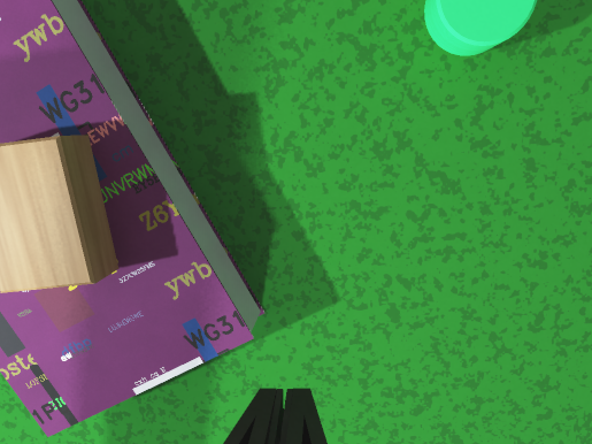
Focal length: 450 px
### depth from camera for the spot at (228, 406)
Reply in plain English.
The distance from the camera to the spot at (228, 406) is 26.6 cm.

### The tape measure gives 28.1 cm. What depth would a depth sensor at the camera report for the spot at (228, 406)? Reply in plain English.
The range from the camera to the spot at (228, 406) is 28.1 cm.

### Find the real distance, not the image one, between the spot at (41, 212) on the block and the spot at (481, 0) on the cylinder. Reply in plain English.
The vector from the spot at (41, 212) on the block to the spot at (481, 0) on the cylinder has a length of 21.2 cm.

